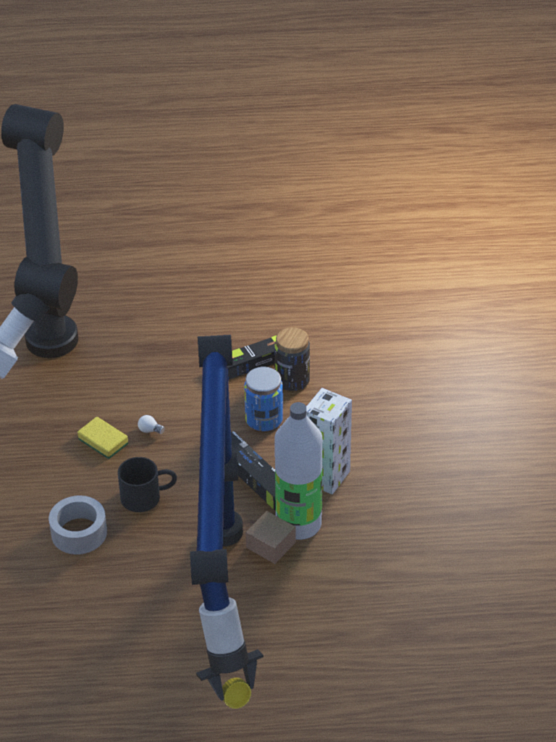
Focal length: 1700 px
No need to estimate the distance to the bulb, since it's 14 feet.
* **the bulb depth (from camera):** 14 feet
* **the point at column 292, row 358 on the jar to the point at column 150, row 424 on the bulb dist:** 1.3 feet
